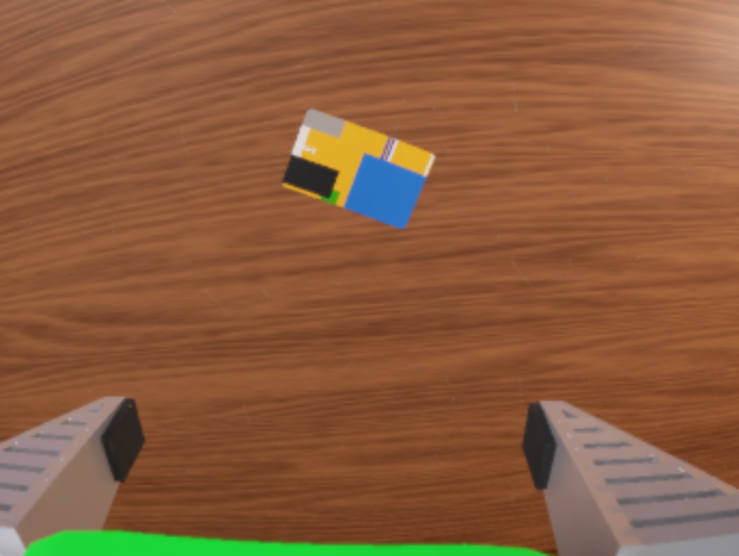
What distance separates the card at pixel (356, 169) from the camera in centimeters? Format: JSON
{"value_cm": 36.2}

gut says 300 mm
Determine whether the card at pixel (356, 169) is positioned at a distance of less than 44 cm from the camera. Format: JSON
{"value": true}

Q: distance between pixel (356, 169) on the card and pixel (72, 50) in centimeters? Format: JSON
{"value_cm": 21.6}

